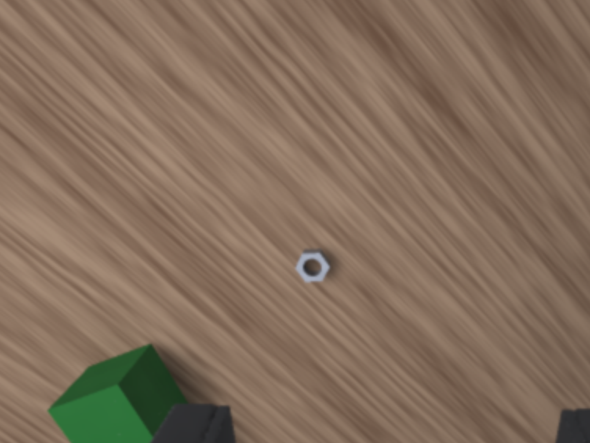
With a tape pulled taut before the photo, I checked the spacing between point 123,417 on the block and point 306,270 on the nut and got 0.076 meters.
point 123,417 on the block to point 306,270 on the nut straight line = 0.076 meters
